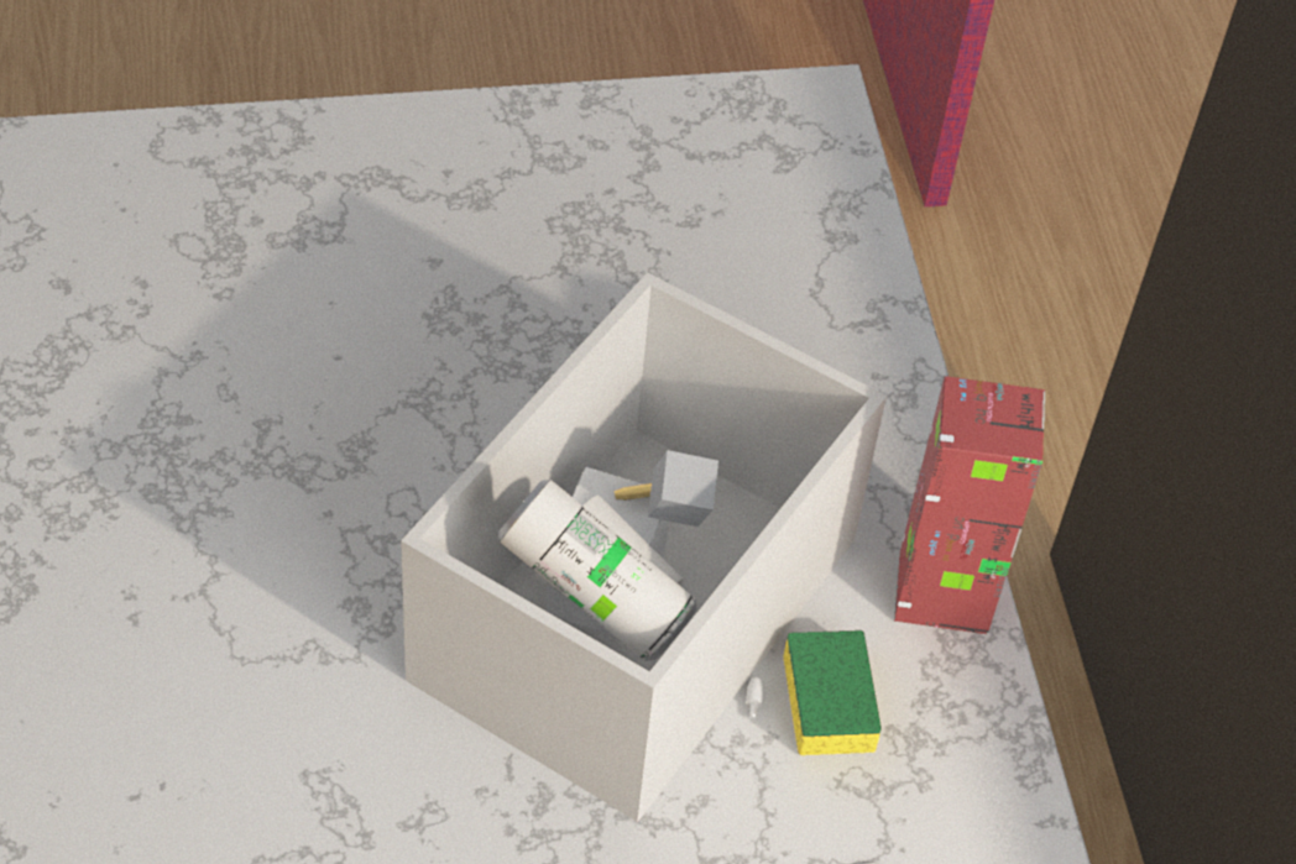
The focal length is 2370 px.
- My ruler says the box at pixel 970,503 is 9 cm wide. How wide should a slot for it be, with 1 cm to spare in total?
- 10 cm
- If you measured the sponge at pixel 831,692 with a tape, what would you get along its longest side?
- 11 cm
